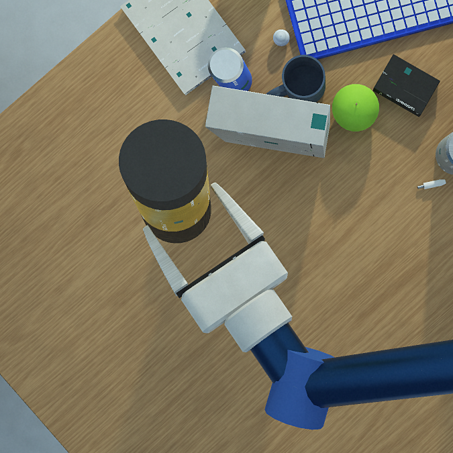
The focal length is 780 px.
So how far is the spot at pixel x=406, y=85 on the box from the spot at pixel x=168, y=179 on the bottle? roughly 56.2 cm
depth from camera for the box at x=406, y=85 roughly 126.2 cm
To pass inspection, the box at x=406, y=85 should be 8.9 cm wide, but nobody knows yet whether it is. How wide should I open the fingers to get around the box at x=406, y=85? roughly 8.8 cm
